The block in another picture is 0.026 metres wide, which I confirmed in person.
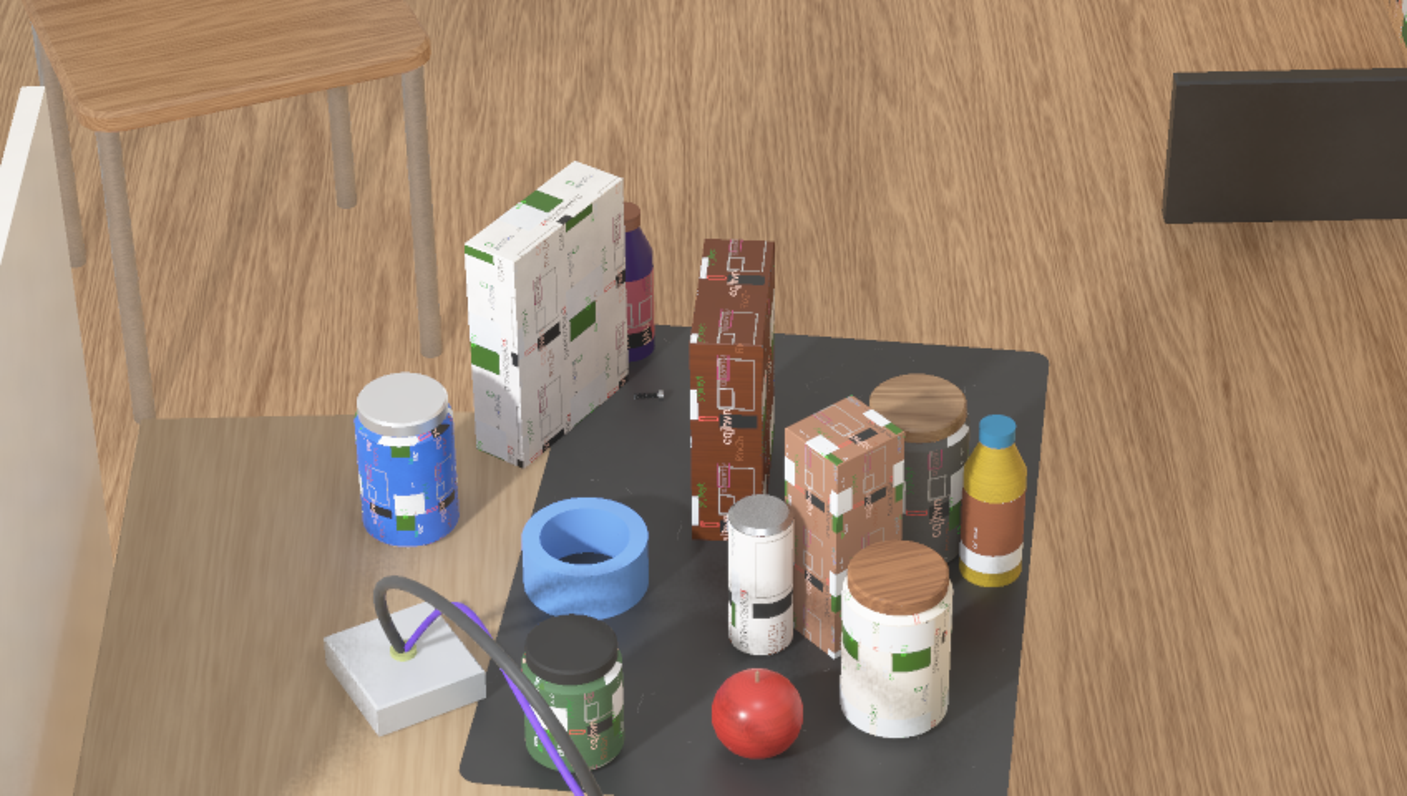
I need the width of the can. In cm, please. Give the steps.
Depth: about 277.3 cm
Endpoints: (729, 575), (792, 575)
Span in the image = 792 - 729 = 63 px
Focal length: about 3430 px
Physical span = depth * span in the image / focal length = 277.3 * 63 / 3430 = 5.1 cm
